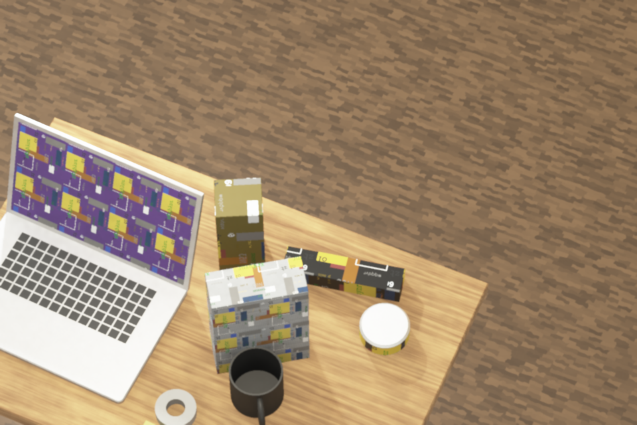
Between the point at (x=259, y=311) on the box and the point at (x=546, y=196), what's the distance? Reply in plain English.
The 3D distance between the point at (x=259, y=311) on the box and the point at (x=546, y=196) comes to 152 centimetres.
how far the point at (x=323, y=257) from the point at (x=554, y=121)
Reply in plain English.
Measured point to point, the point at (x=323, y=257) and the point at (x=554, y=121) are 138 centimetres apart.
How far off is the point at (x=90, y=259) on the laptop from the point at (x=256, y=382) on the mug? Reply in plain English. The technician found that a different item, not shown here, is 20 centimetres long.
The 3D distance between the point at (x=256, y=382) on the mug and the point at (x=90, y=259) on the laptop comes to 37 centimetres.
